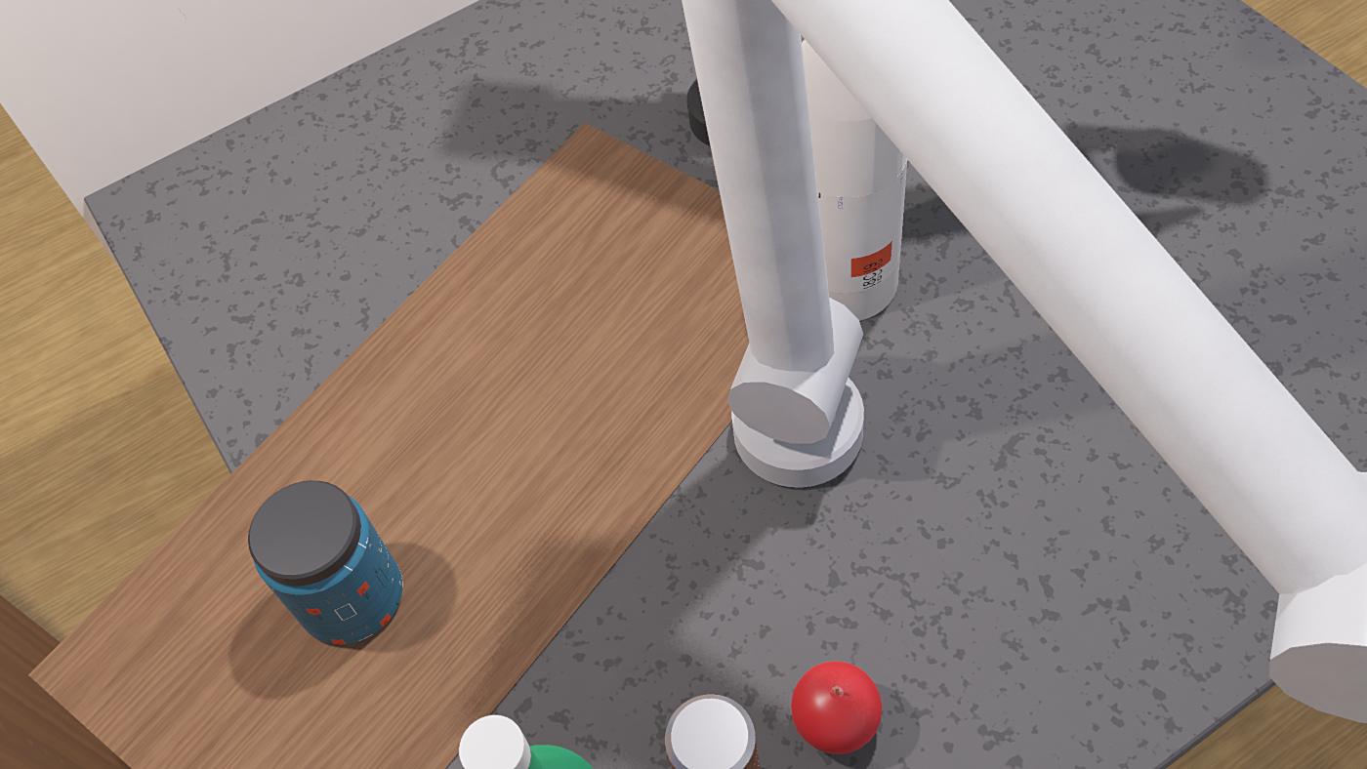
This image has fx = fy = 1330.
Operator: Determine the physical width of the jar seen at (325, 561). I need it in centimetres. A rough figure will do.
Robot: Roughly 8 centimeters.
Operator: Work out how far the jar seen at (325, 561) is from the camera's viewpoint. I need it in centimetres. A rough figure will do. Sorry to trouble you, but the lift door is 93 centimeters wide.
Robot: Roughly 88 centimeters.
